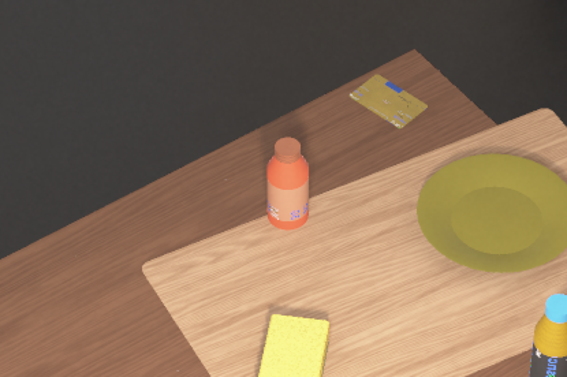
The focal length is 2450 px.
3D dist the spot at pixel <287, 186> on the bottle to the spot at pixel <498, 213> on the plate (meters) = 0.26
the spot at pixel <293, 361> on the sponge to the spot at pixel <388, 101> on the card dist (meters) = 0.46
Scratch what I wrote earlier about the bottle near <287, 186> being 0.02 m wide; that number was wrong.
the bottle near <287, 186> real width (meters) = 0.05
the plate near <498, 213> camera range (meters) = 2.91
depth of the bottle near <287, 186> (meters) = 2.84
